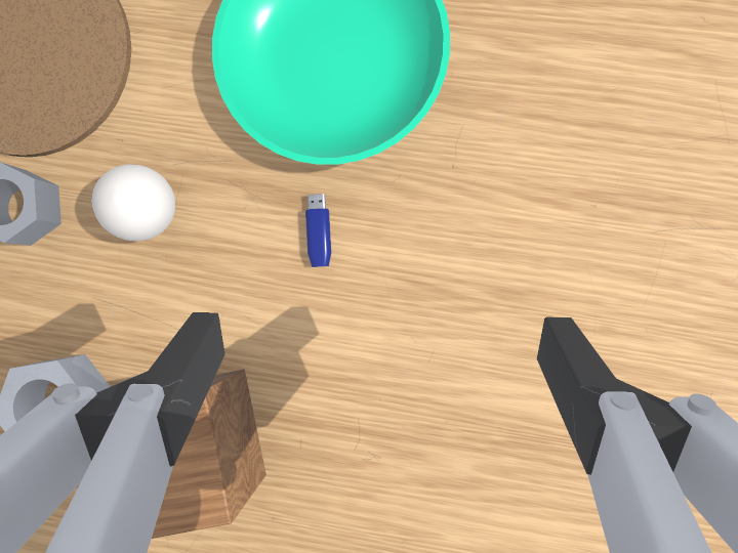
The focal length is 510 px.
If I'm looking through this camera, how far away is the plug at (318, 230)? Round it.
It's 9 inches away.
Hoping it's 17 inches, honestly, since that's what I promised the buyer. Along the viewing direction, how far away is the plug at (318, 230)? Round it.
9 inches.
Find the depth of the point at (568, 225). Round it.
9 inches from the camera.
